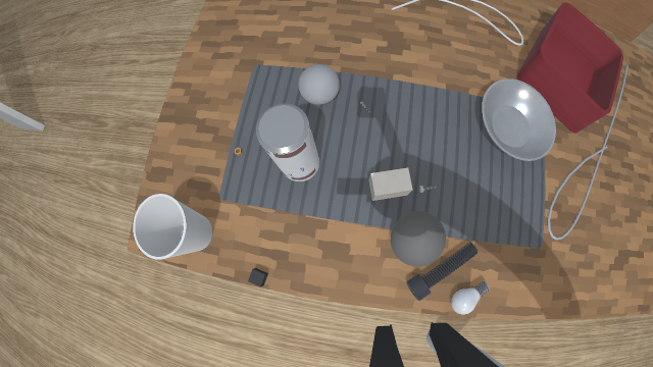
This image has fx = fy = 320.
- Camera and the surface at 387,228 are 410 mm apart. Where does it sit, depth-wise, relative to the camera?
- 410 mm.
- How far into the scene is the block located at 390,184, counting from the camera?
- 381 mm.
